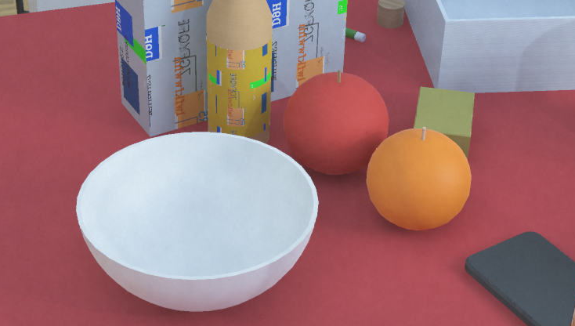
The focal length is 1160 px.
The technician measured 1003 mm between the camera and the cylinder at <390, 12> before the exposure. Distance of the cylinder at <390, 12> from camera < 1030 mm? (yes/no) Yes
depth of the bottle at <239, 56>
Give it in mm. 806 mm
